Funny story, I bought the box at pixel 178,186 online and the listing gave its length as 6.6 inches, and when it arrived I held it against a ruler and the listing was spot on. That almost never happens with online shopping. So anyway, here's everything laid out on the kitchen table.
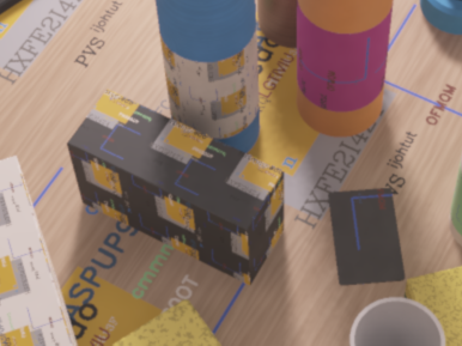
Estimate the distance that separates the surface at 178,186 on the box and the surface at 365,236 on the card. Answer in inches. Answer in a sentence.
The straight-line distance between the surface at 178,186 on the box and the surface at 365,236 on the card is 6.2 inches.
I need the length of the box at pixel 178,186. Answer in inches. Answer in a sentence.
The true length of the box at pixel 178,186, not its pixel size, is 6.6 inches.
